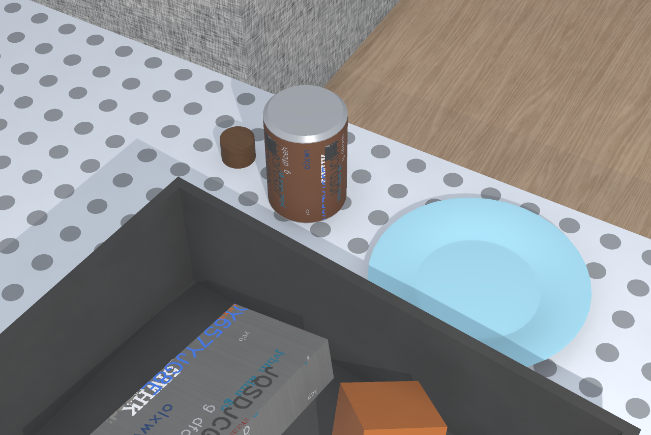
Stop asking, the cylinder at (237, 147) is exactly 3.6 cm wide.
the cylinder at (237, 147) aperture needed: 3.6 cm
